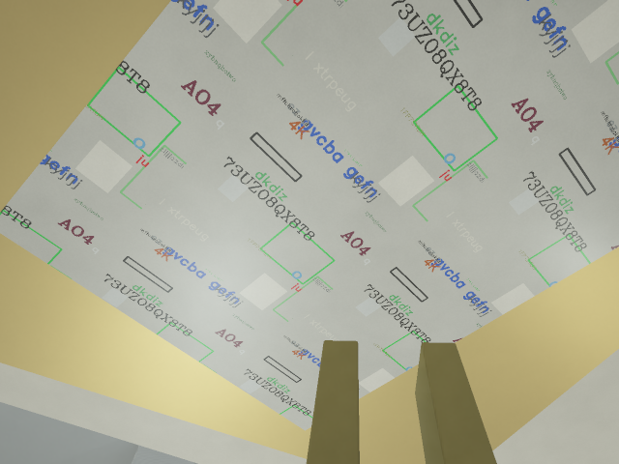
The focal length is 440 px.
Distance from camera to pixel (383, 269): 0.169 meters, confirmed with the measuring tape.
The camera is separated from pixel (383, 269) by 0.169 meters.
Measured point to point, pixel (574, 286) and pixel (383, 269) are 0.077 meters apart.
